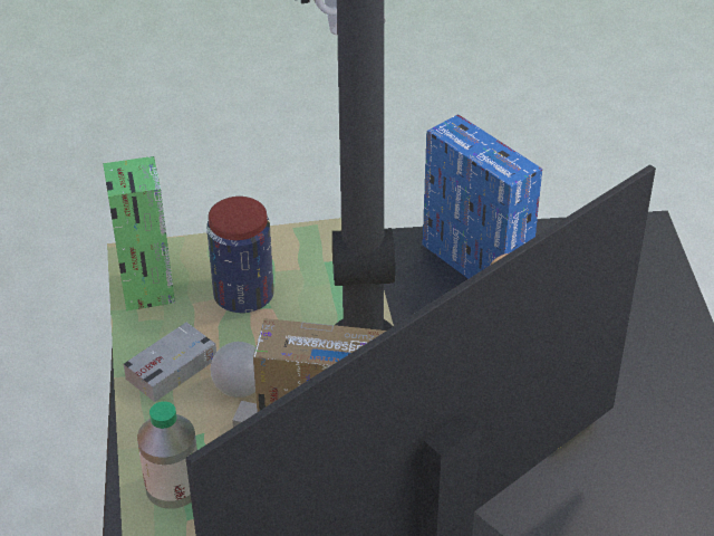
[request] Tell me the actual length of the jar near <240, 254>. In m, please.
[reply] 0.16
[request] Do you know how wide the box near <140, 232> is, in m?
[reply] 0.06
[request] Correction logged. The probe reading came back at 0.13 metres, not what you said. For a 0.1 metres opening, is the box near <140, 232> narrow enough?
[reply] No
